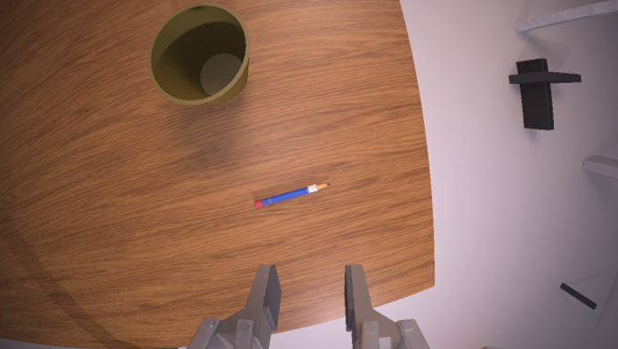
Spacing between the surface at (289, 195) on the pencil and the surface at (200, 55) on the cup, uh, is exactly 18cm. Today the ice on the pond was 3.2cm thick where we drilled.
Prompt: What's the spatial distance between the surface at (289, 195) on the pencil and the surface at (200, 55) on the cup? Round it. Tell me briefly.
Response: It's 18cm.

